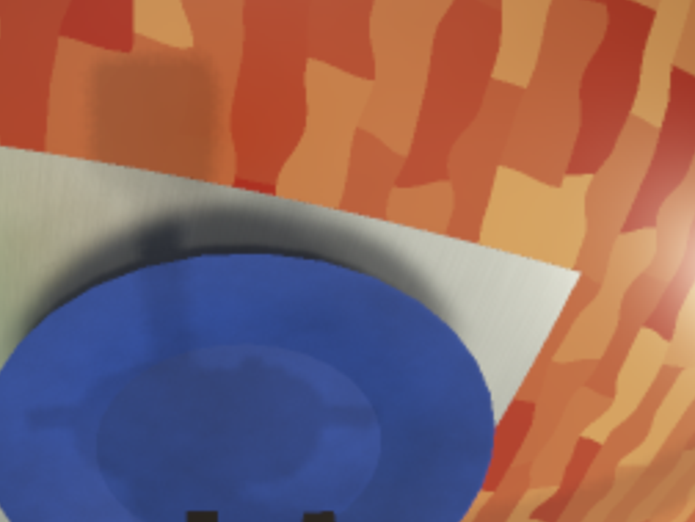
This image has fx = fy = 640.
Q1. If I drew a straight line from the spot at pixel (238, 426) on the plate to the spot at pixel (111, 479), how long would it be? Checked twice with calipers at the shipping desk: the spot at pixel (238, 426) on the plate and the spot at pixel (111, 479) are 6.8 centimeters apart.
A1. 6.8 centimeters

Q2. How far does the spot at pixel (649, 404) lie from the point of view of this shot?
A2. ~31.2 centimeters

